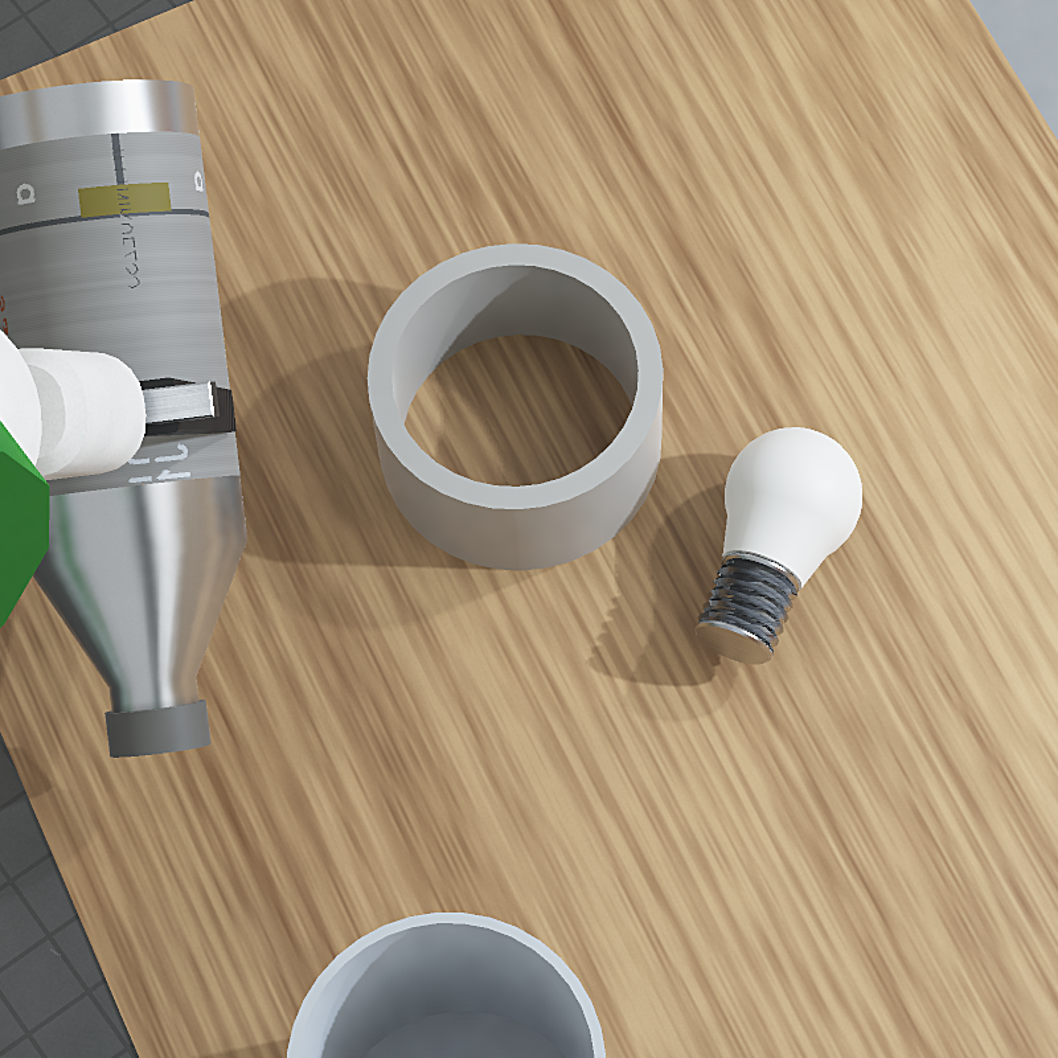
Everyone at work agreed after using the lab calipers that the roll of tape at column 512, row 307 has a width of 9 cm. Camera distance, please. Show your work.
True span ≈ 9.0 cm (as stated)
Opposite edges: (370, 406), (661, 406)
Apparent span = 661 - 370 = 291 px
Focal length ≈ 3110 px
Depth = focal length * true span / apparent span = 3110 * 9.0 / 291 = 96.2 cm
